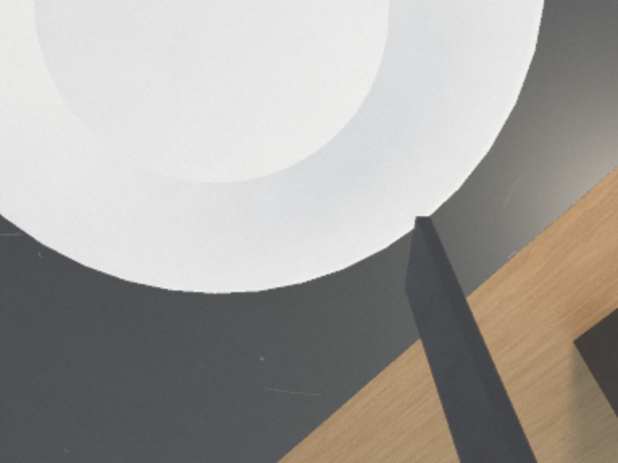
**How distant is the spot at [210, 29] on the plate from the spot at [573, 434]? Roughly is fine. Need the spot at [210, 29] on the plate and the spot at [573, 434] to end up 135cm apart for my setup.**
147cm

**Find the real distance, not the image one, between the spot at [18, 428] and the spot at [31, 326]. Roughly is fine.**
9cm

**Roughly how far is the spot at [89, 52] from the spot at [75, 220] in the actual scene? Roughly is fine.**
7cm

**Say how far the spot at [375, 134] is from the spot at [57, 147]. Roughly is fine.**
13cm

